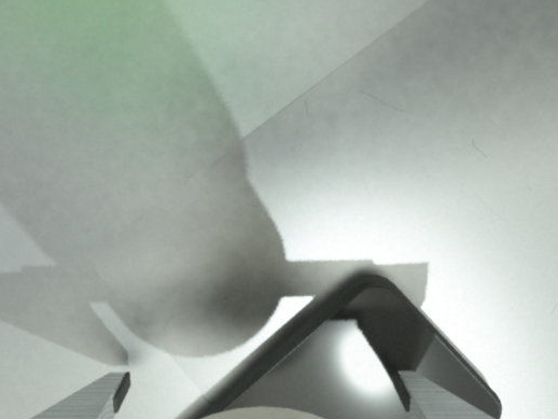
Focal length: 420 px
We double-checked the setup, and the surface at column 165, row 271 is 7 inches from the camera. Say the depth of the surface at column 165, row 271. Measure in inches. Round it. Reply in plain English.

That's 7 inches.

